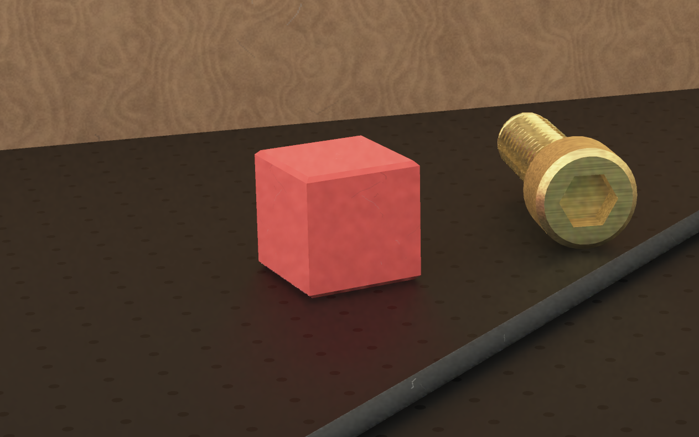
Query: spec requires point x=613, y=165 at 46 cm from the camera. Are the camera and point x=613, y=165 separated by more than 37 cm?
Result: yes
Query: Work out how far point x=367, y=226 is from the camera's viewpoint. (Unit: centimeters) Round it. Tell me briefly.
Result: 51 cm.
